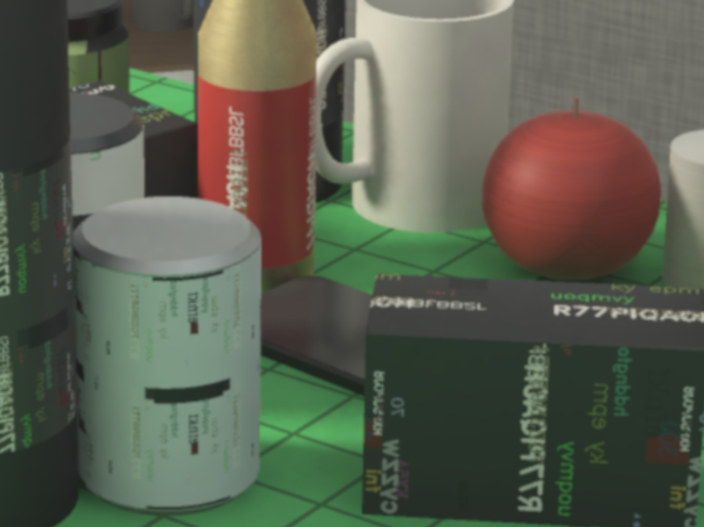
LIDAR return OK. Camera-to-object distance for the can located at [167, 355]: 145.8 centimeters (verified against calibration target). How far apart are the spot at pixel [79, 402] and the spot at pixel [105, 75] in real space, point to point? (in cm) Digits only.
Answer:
44.6
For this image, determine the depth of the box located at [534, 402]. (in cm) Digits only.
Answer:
147.2
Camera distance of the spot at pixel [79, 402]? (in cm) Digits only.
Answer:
150.3
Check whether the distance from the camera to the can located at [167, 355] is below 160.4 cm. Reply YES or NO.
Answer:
YES
